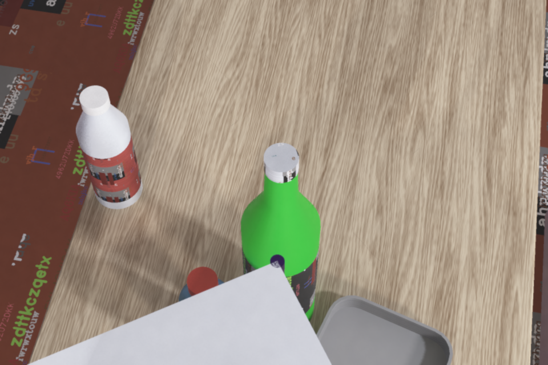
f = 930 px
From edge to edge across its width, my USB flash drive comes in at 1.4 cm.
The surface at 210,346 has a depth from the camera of 48.3 cm.
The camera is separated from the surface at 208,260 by 107.2 cm.
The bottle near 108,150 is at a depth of 100.4 cm.
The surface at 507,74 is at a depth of 121.5 cm.
